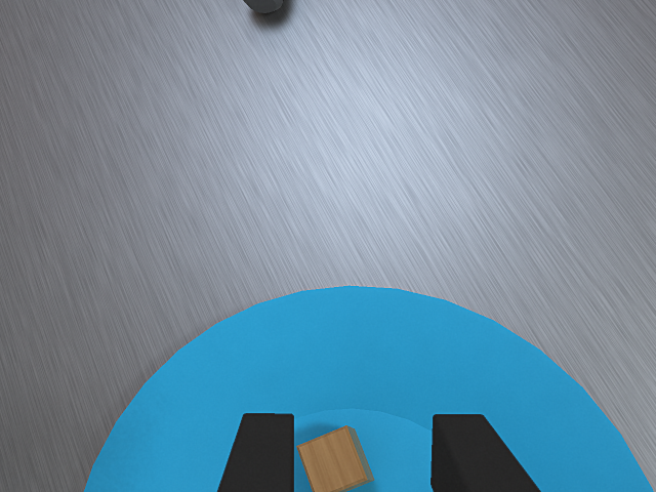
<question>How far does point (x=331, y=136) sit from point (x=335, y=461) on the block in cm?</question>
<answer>15.7</answer>
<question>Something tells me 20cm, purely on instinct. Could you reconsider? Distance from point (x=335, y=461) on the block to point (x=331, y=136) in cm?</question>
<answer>15.7</answer>
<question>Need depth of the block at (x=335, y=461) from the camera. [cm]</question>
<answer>28.2</answer>
